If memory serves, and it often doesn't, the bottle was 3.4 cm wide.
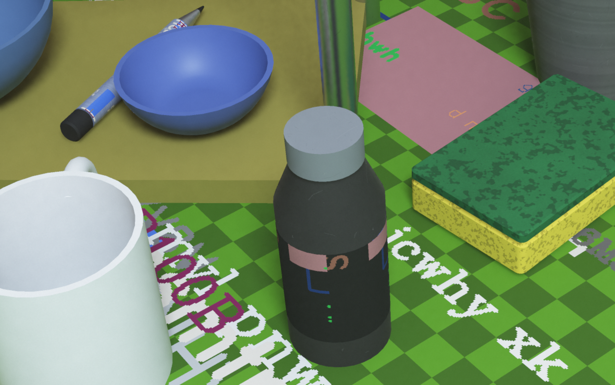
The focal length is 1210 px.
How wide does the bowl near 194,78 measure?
7.9 cm
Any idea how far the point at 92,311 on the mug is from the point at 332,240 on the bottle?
9.4 cm
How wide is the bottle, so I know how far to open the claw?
4.3 cm
